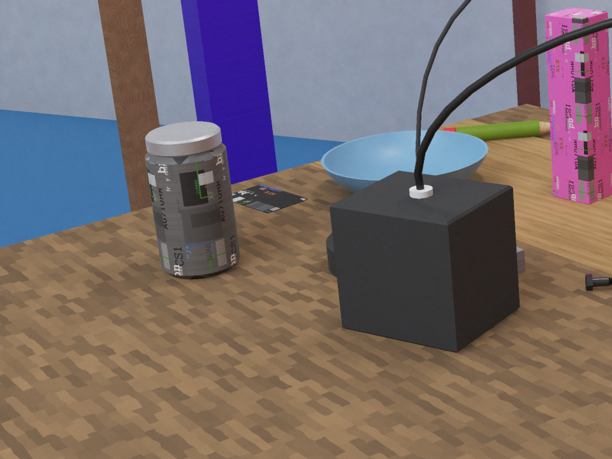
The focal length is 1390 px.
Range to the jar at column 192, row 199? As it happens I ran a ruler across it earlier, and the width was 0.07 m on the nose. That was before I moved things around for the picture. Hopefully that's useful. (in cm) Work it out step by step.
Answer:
Real size ≈ 7.0 cm (your figure)
Endpoints: (151, 205), (231, 195)
Size in the image = sqrt((231 - 151)^2 + (205 - 195)^2) = 81 px
Depth = focal length * real size / size in the image = 1390 * 7.0 / 81 = 120.1 cm
